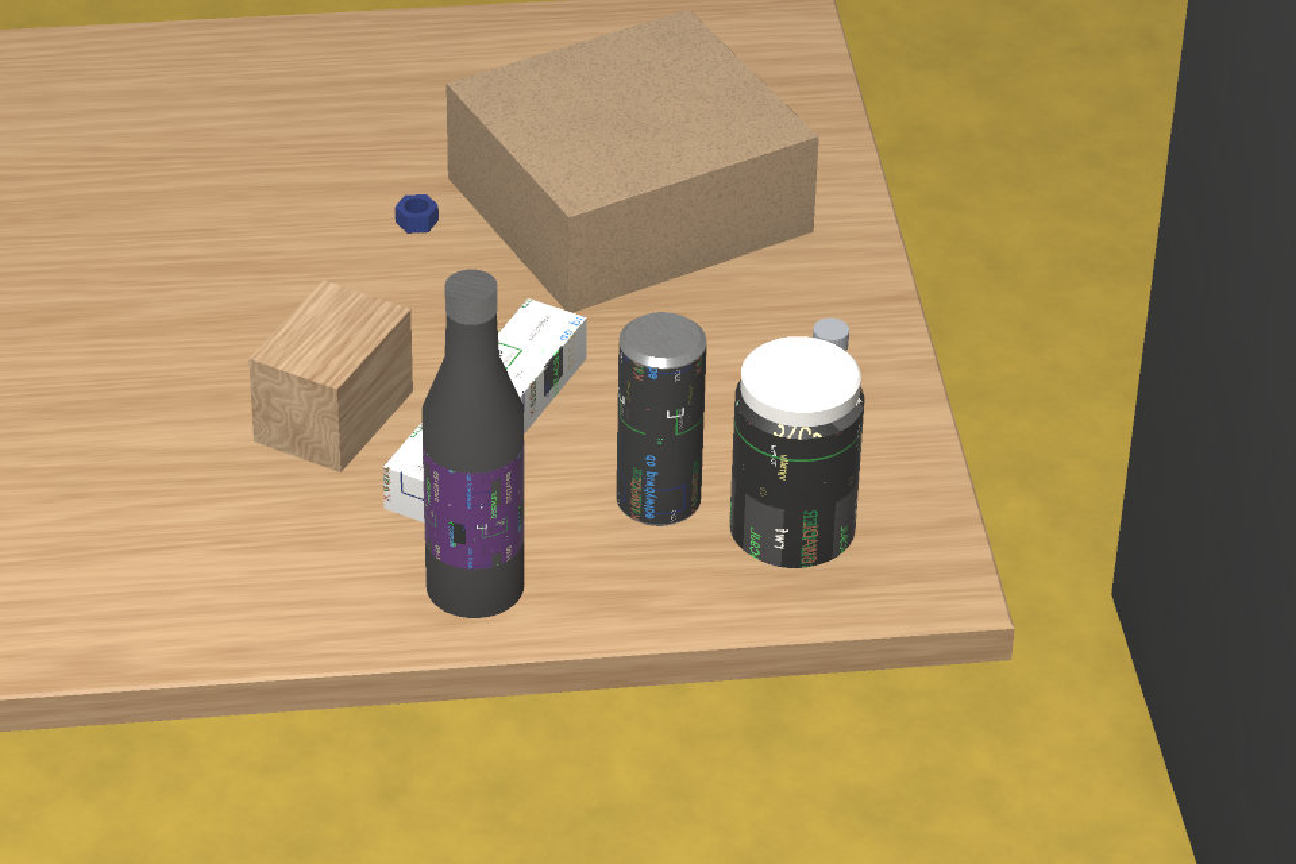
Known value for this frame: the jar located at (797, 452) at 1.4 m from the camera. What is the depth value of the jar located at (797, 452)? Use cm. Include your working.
Distance ≈ 140.0 cm (given)
So the depth is 140.0 cm.
